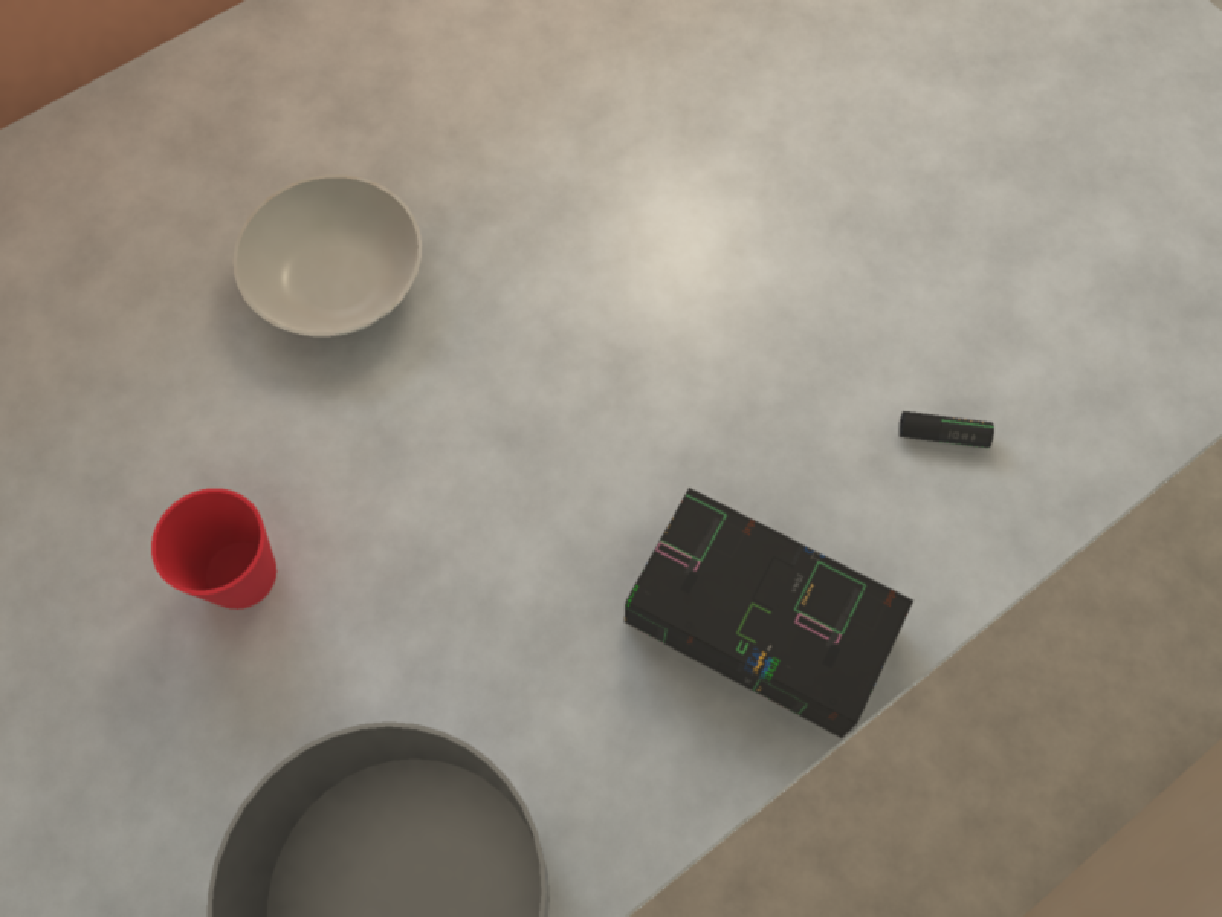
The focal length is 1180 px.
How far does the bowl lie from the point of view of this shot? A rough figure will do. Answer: 100 cm
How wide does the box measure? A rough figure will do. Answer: 11 cm
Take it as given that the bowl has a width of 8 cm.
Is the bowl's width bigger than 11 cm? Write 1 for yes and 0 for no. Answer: 0
